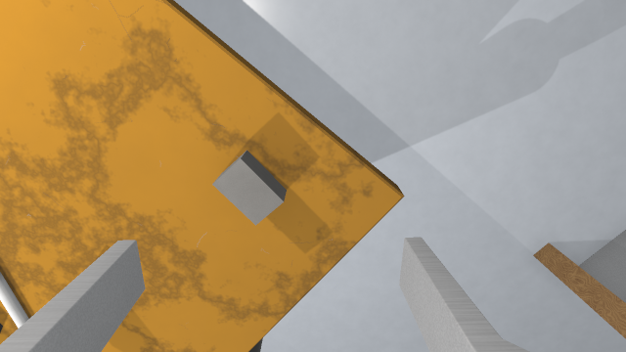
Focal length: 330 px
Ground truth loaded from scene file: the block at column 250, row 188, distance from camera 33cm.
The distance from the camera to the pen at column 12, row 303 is 40.9cm.
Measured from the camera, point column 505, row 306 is 175.4cm away.
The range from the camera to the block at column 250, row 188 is 33cm.
